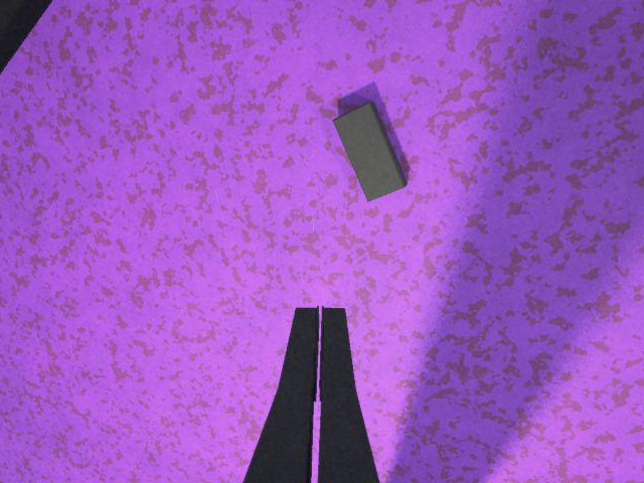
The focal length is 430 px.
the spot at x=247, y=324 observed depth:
48.4 cm
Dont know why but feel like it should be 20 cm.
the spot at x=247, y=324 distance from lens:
48.4 cm
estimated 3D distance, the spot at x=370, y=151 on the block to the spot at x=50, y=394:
60.2 cm
